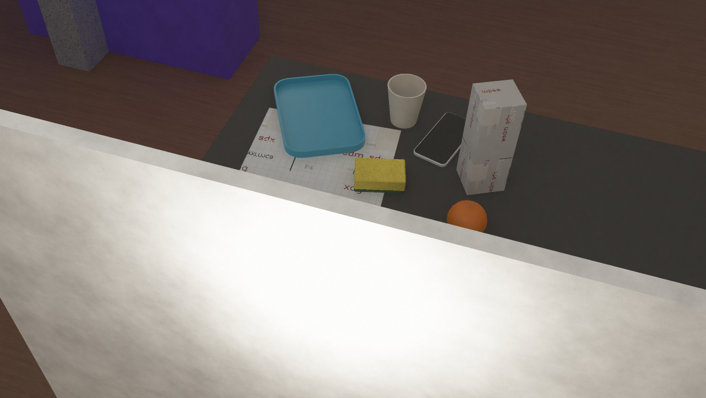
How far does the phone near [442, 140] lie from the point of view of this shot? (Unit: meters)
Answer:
About 1.496 m from the camera.
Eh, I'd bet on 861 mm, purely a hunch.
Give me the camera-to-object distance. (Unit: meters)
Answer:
Looks like 1.496 m.
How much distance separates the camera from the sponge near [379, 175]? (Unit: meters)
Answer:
Roughly 1.385 m.
